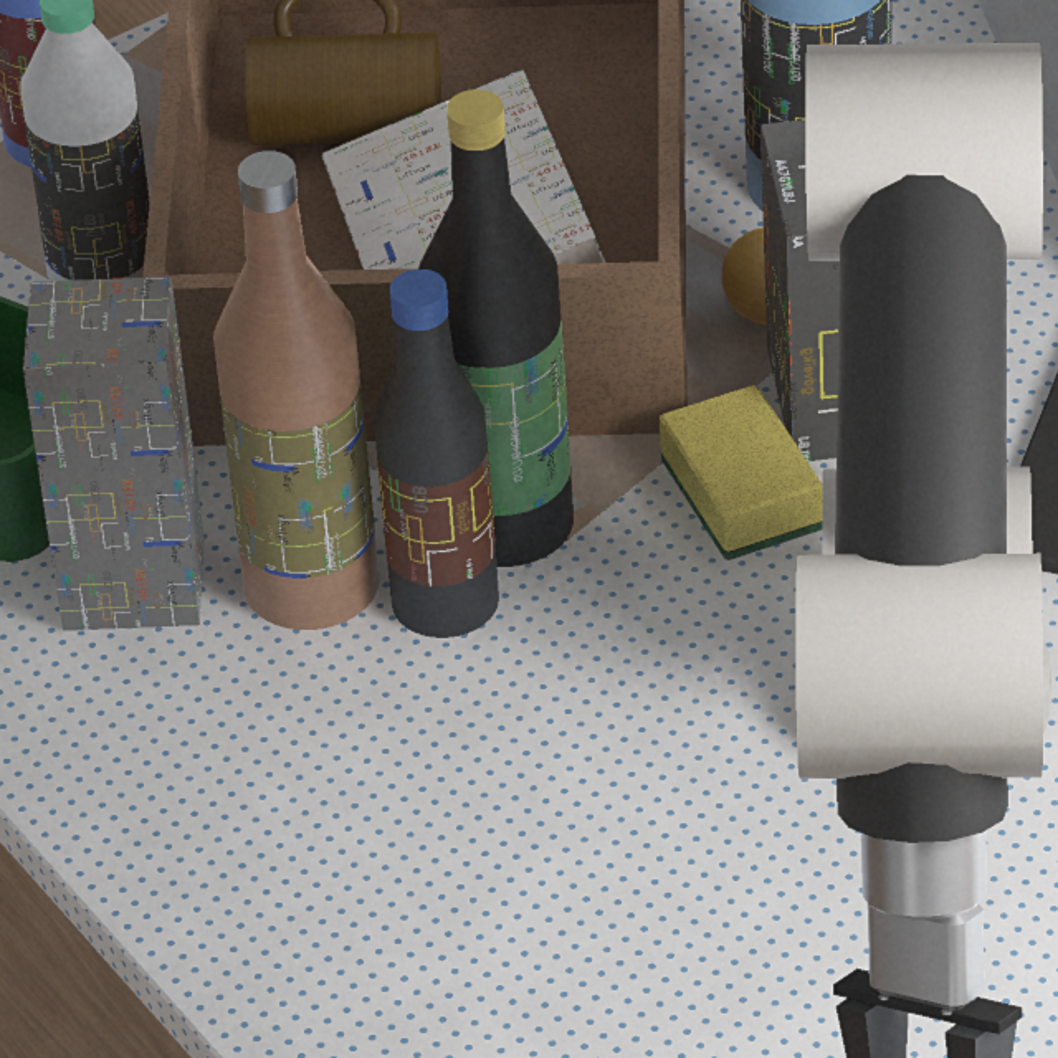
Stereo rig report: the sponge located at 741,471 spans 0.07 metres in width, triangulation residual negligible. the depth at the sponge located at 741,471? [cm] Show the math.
True span: about 7.0 cm (as stated)
Opposite edges: (690, 505), (791, 440)
Span in the image = sqrt((791 - 690)^2 + (505 - 440)^2) = 120 px
Focal length: about 5850 px
Depth = focal length * true span / span in the image = 5850 * 7.0 / 120 = 341.2 cm
